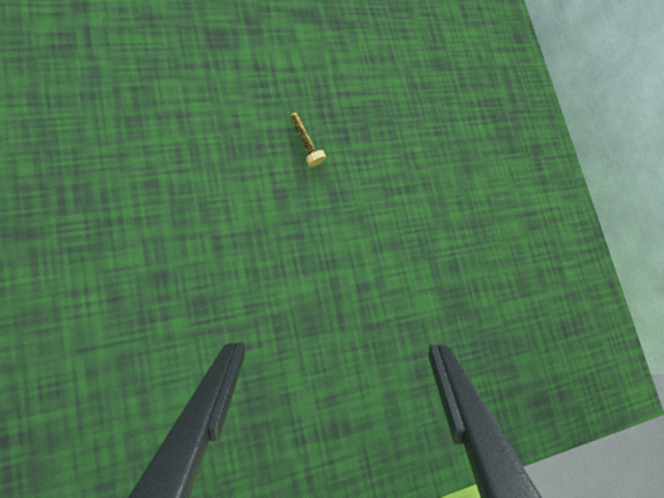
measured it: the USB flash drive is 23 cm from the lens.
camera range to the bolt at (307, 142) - 40.6 cm
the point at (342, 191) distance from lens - 41.8 cm
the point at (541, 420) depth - 41.6 cm
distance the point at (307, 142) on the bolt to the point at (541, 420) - 34.2 cm
